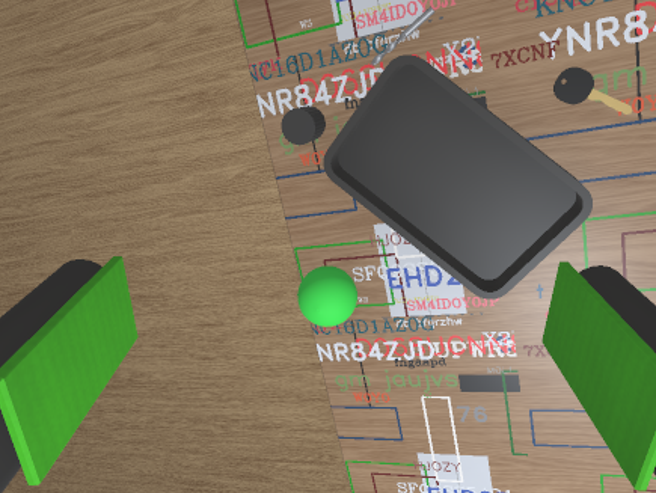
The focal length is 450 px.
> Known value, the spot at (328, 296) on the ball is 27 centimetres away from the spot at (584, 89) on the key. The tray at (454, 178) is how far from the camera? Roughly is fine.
39 centimetres.
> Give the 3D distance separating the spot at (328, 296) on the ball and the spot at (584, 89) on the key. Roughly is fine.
27 centimetres.
